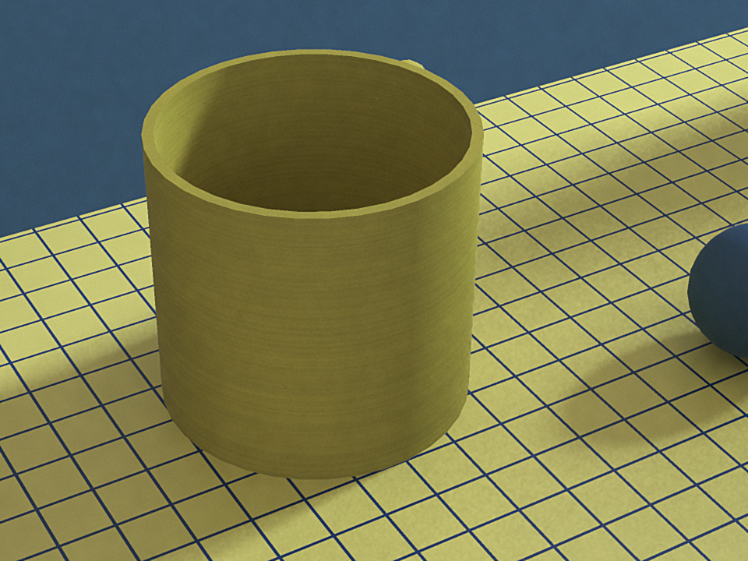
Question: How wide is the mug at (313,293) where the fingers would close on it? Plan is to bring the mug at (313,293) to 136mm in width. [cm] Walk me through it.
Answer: Depth ≈ 41.9 cm
Endpoints: (152, 264), (475, 264)
Size in the image = 475 - 152 = 323 px
Focal length ≈ 1600 px
Real size = depth · size in the image / focal length = 41.9 · 323 / 1600 = 8.5 cm
